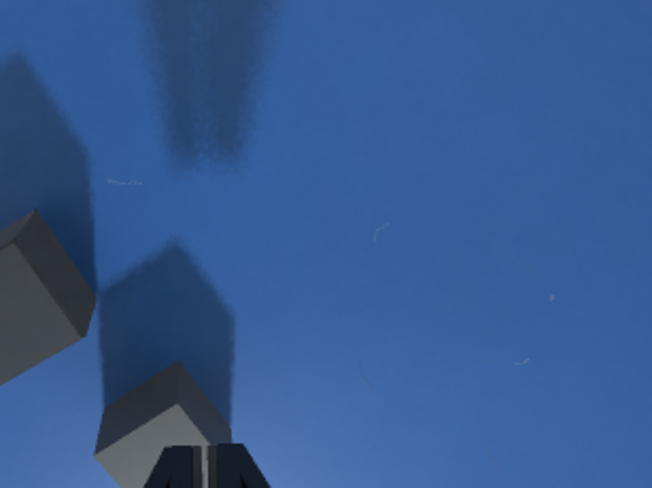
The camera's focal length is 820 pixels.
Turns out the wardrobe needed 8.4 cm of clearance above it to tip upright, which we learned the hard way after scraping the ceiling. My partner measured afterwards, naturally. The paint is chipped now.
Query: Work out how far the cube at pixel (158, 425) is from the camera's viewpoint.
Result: 16 cm
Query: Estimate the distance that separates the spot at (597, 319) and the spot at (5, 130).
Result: 13.5 cm
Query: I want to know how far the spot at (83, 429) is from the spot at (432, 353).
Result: 8.2 cm
